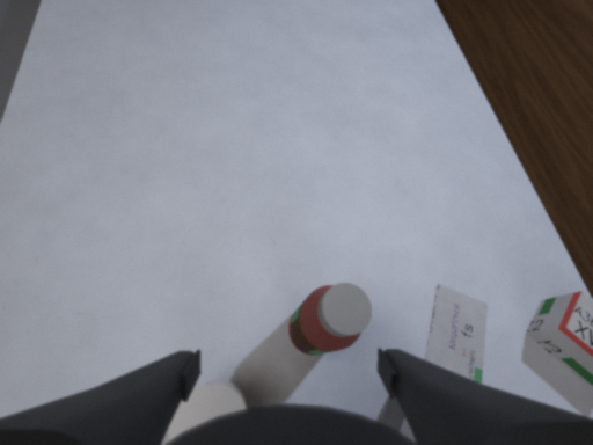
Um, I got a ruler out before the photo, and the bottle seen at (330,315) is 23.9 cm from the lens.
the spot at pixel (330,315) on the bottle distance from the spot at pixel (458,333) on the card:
24.9 cm
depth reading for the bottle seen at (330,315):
23.9 cm
